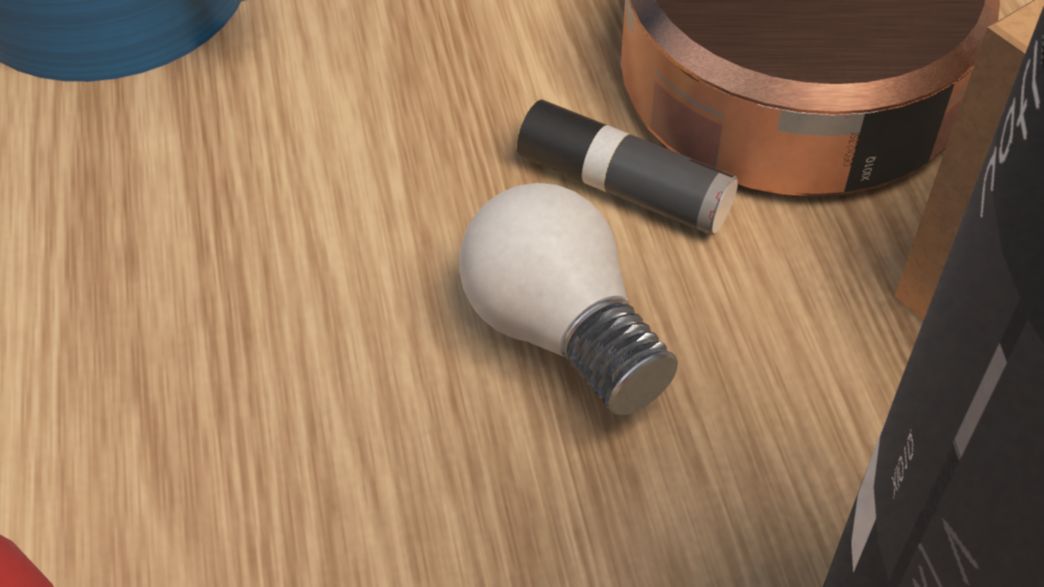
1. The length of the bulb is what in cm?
5 cm
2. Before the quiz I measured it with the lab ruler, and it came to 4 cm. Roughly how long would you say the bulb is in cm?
4 cm
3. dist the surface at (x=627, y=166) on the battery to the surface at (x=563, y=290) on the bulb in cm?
4 cm
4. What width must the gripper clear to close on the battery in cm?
1 cm
